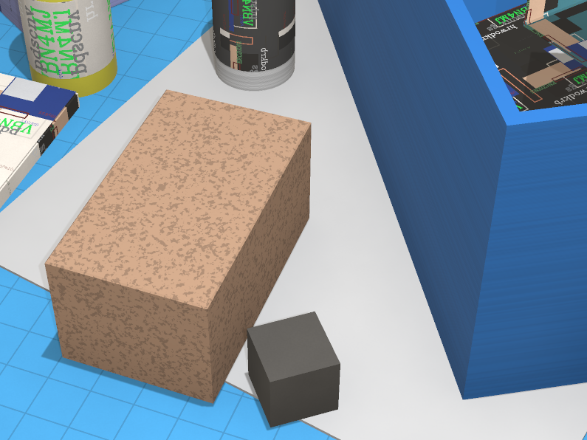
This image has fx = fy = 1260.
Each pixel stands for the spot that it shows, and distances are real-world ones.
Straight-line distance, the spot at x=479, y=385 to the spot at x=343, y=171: 6.9 inches.
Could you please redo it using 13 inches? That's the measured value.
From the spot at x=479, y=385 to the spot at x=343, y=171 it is 13 inches.
